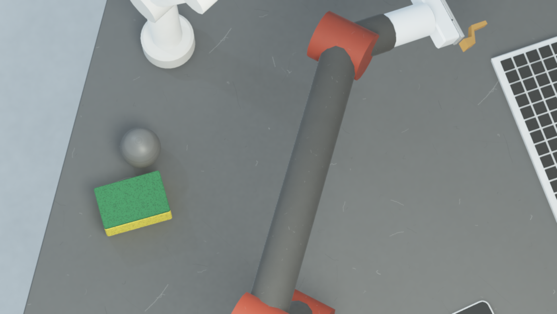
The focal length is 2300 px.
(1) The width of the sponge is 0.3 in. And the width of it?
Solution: Roughly 0.3 ft. The 0.3 in figure must have the wrong number or unit.
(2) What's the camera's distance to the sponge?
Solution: 10.3 ft
